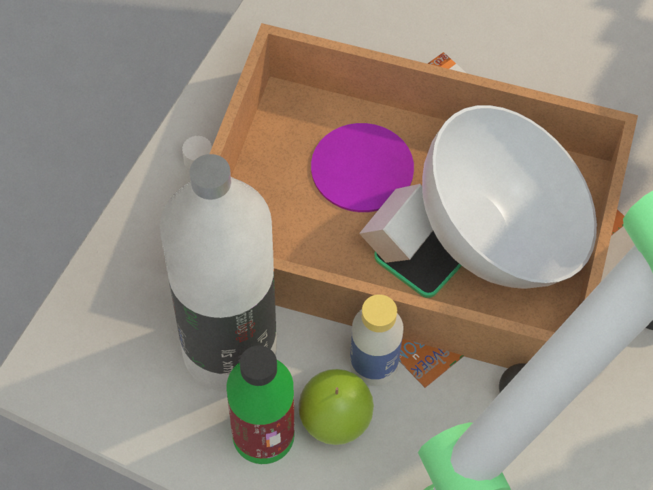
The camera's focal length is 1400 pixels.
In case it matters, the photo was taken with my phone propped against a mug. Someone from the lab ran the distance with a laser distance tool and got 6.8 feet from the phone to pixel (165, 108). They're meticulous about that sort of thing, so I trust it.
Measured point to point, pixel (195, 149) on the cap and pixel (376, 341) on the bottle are 0.9 feet apart.
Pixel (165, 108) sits 6.8 feet from the camera.
